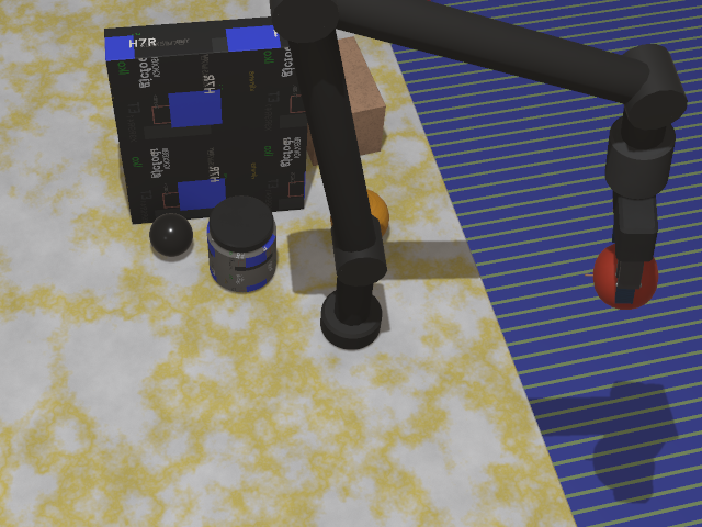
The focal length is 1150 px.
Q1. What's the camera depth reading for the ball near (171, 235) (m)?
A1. 1.46 meters

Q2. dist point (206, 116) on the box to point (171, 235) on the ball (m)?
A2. 0.17 meters

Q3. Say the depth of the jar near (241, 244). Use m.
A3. 1.39 meters

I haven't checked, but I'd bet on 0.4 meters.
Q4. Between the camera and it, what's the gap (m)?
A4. 1.39 meters

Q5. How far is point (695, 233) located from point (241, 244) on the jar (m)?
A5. 1.42 meters

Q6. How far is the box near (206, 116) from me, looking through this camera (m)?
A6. 1.38 meters

